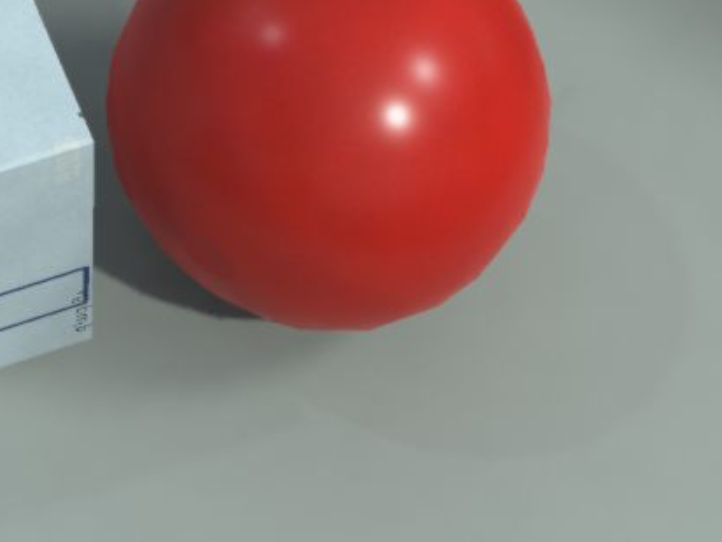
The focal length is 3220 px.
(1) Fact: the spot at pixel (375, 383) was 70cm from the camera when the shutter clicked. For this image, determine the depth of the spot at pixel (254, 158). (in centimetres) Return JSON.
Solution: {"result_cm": 63.5}
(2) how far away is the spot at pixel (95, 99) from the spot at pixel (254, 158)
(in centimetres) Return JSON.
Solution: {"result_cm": 10.3}
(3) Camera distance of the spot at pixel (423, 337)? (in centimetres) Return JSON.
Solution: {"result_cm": 70.6}
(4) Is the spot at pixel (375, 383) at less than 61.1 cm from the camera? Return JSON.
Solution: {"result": false}
